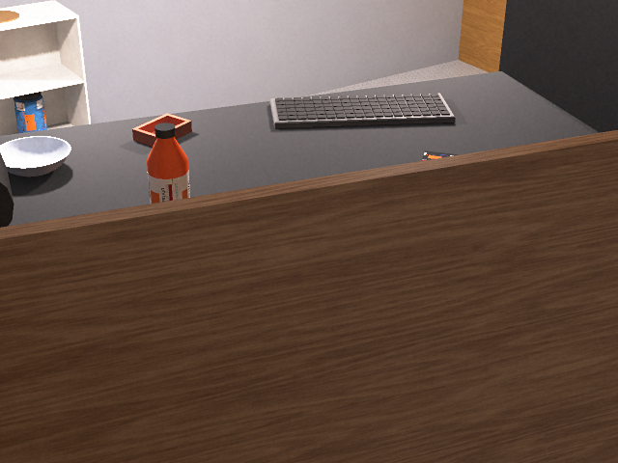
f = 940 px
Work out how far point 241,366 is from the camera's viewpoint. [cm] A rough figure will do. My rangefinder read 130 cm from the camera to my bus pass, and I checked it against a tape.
Somewhere near 90 cm.
